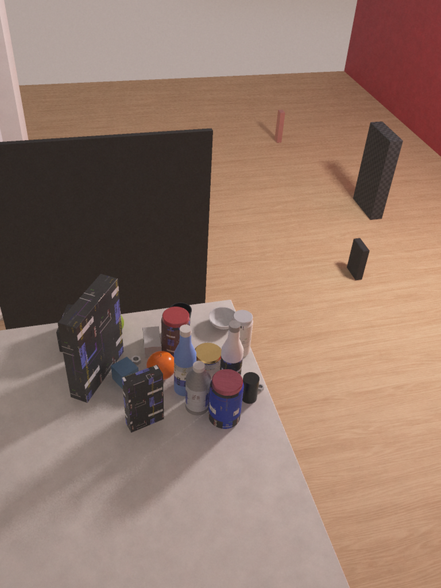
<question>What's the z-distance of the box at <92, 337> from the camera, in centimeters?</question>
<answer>150</answer>
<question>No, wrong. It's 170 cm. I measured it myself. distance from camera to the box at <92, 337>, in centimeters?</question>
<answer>170</answer>
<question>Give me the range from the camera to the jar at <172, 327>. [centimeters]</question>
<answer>185</answer>
